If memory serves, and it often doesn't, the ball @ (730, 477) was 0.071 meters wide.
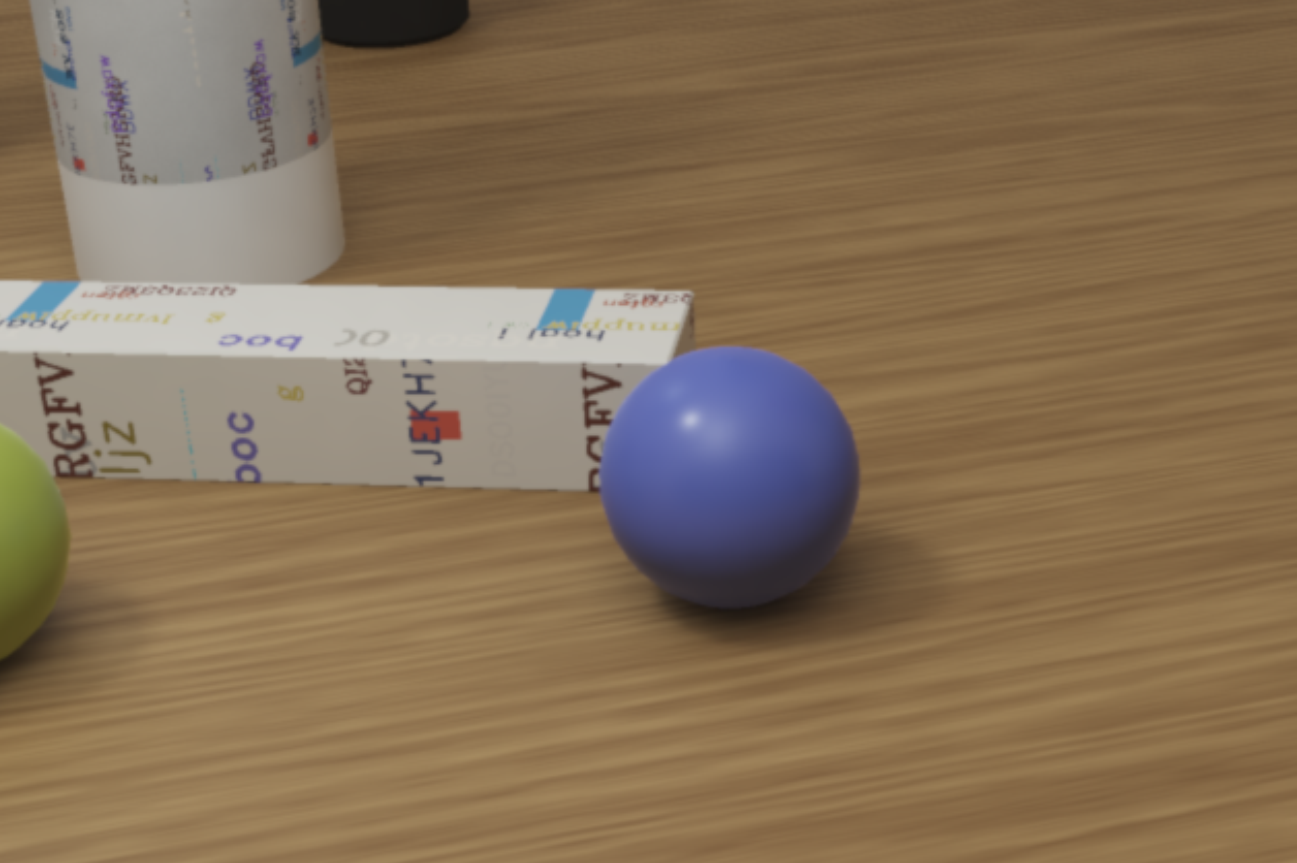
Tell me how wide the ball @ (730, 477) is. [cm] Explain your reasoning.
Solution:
Depth: about 51.3 cm
Opposite edges: (599, 477), (858, 477)
Size in the image = 858 - 599 = 259 px
Focal length: about 2260 px
Actual size = depth * size in the image / focal length = 51.3 * 259 / 2260 = 5.9 cm
